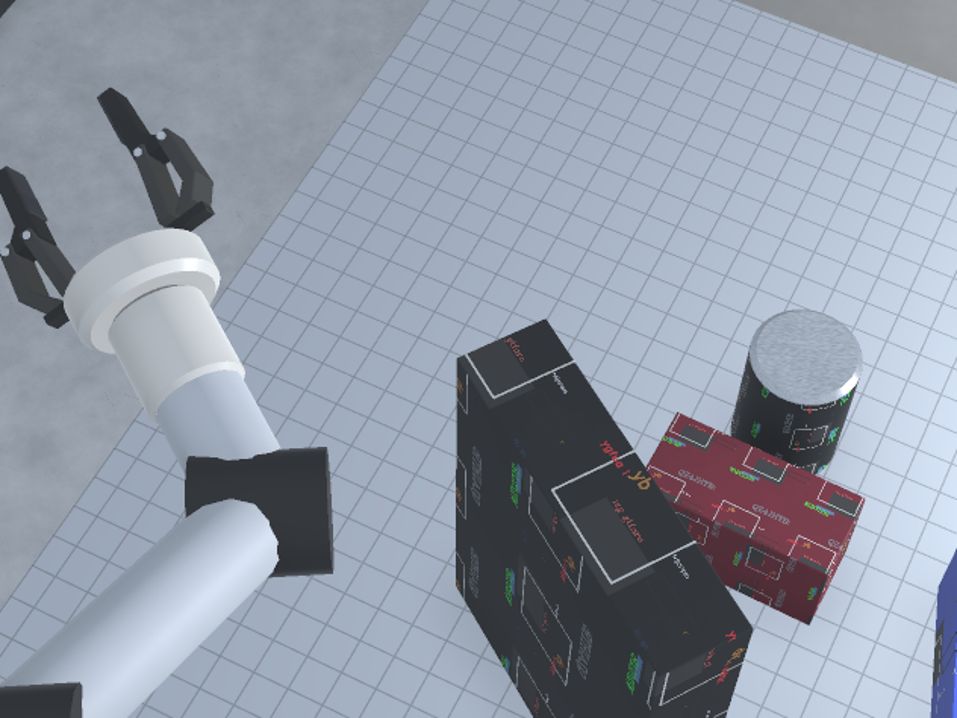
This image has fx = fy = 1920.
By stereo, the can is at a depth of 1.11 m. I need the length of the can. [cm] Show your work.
Distance from the camera = 111.0 cm, as given
Edges: (773, 454), (821, 312)
Apparent size = √((821 − 773)² + (454 − 312)²) = 150 px
Actual size = distance from the camera × apparent size / focal length = 111.0 × 150 / 1920 = 8.7 cm
